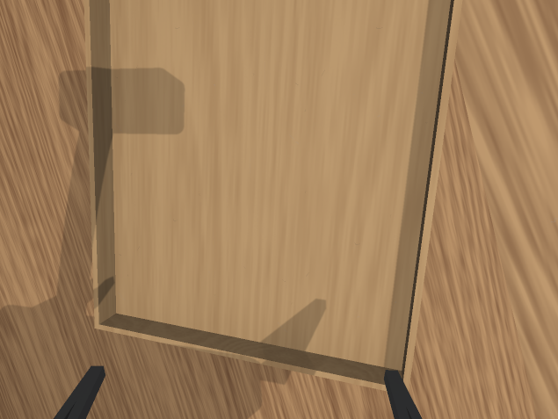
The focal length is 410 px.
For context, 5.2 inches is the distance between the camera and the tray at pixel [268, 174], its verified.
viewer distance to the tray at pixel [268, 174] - 5.2 inches
